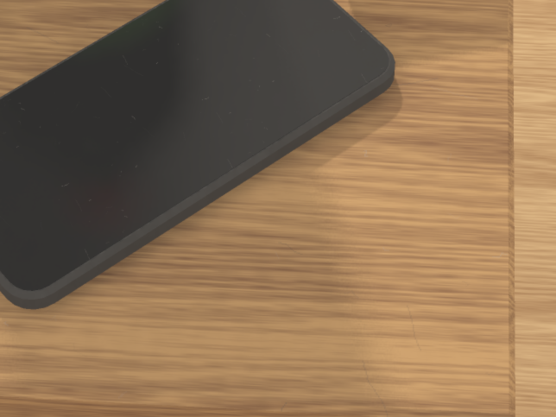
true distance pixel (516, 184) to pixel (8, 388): 36.5 inches
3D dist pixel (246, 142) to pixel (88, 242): 2.3 inches
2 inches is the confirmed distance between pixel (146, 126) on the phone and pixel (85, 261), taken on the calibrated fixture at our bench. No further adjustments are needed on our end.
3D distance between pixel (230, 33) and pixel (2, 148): 3.1 inches
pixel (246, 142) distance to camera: 23.9 inches
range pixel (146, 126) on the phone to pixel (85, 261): 2 inches
